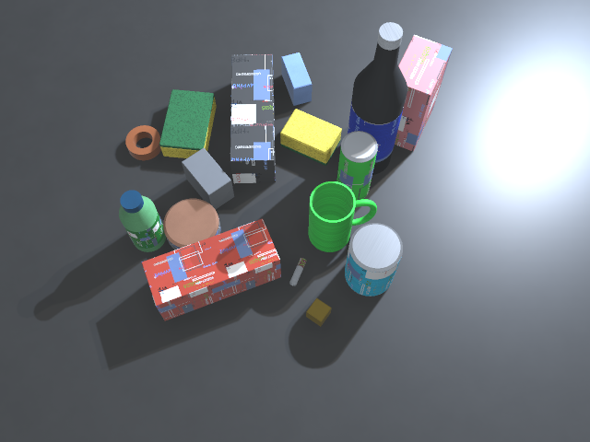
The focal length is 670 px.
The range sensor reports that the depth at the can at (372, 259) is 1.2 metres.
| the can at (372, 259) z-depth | 1.2 metres |
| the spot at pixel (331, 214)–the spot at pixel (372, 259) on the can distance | 0.217 metres |
